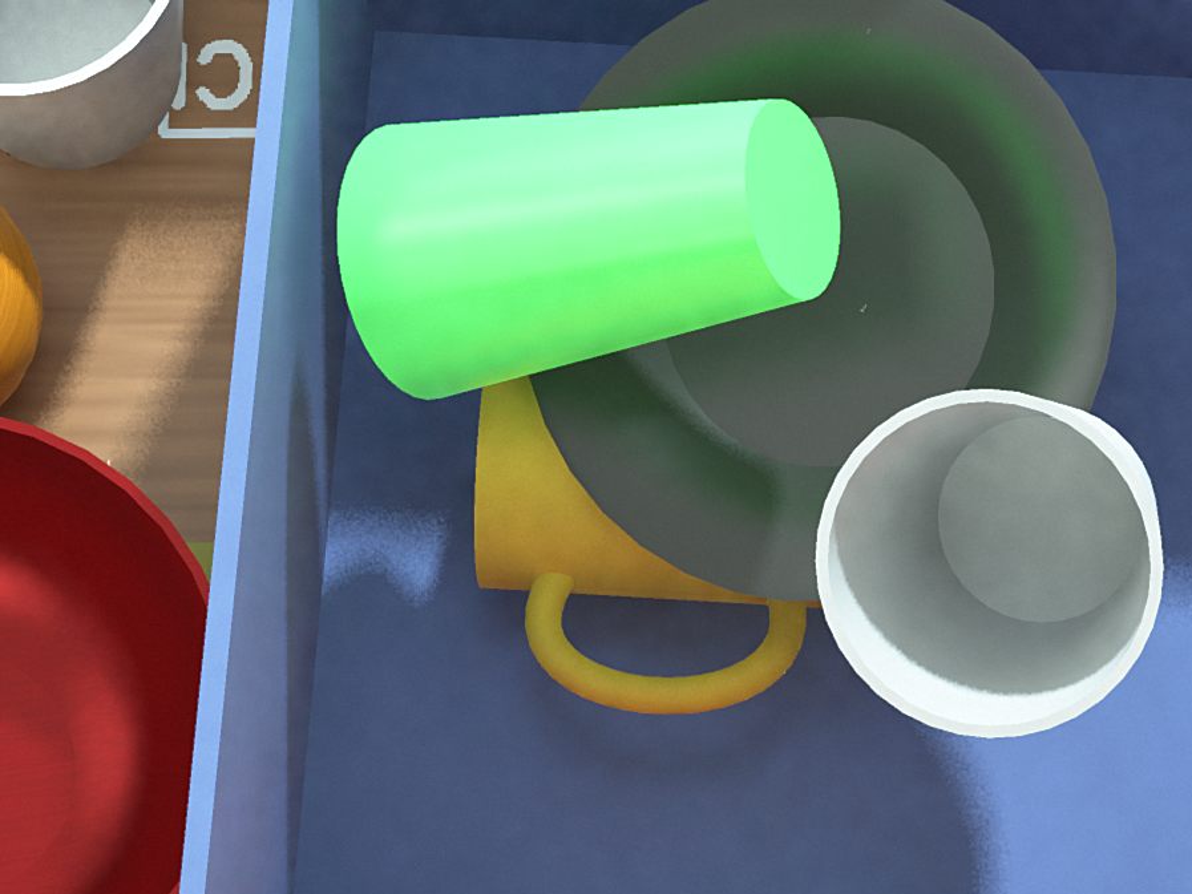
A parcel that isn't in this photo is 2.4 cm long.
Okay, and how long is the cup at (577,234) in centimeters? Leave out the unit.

12.8

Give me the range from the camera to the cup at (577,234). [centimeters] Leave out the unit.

118.7

